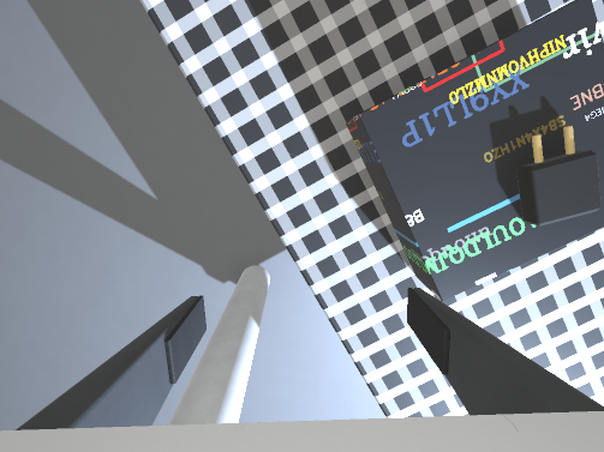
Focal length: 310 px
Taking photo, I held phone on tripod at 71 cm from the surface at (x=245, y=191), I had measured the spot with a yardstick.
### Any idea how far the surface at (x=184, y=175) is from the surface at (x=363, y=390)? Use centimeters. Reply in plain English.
I get 70 cm.

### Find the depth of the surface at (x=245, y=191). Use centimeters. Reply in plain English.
The answer is 71 cm.

